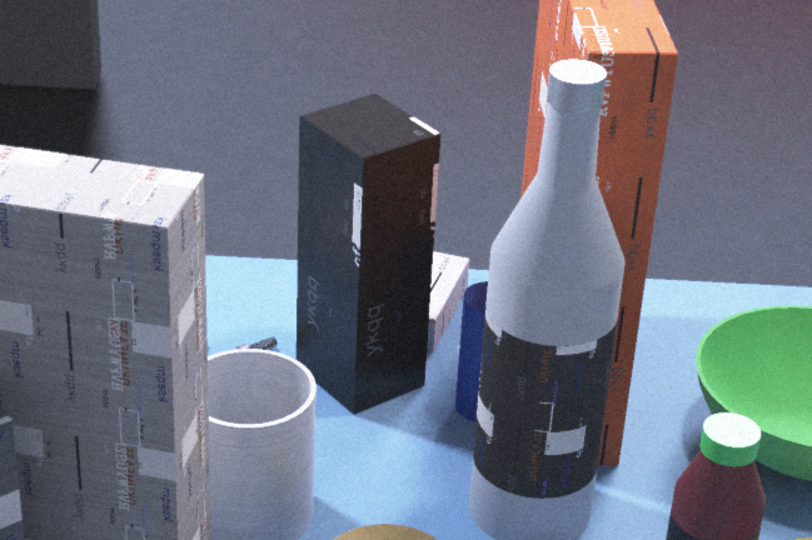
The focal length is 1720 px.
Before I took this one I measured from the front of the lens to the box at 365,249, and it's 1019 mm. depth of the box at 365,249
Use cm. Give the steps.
Depth ≈ 101.9 cm (from the question)
There's nothing to calculate: the depth is 101.9 cm.
